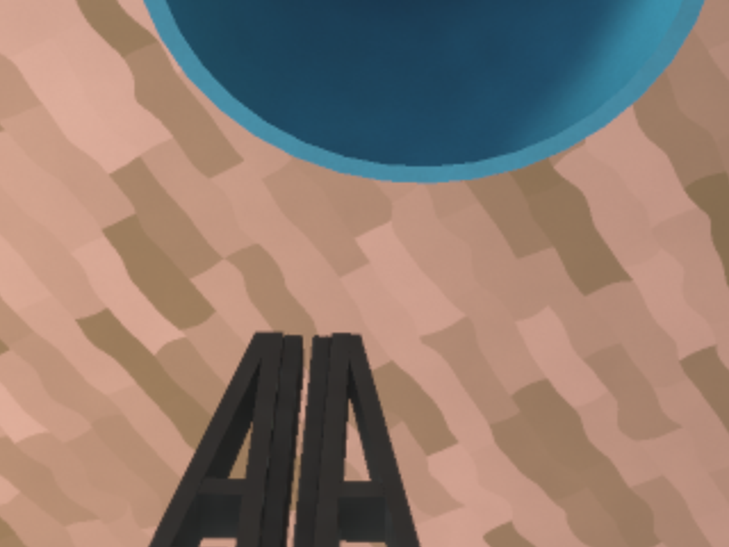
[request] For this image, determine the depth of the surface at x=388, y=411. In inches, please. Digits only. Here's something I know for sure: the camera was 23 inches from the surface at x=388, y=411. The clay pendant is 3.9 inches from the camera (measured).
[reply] 23
